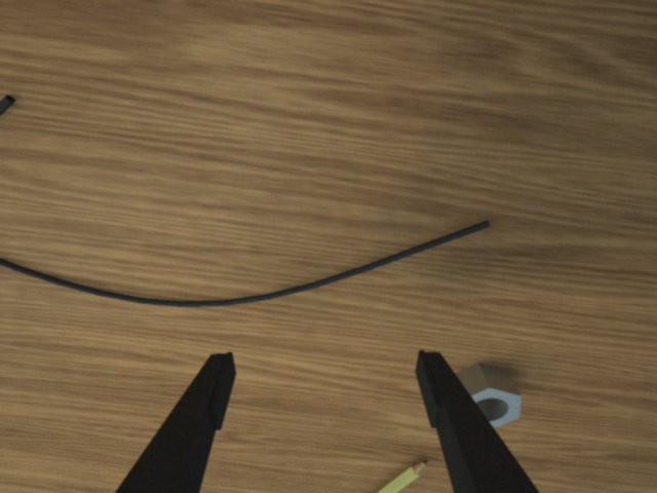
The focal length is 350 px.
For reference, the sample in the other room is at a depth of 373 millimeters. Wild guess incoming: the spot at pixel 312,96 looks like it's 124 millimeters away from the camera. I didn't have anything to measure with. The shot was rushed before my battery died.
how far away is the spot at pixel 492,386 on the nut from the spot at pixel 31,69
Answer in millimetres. about 242 millimeters
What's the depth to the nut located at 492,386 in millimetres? about 178 millimeters
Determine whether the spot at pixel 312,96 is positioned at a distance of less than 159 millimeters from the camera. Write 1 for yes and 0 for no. 1
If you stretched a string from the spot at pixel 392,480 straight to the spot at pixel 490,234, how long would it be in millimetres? about 203 millimeters
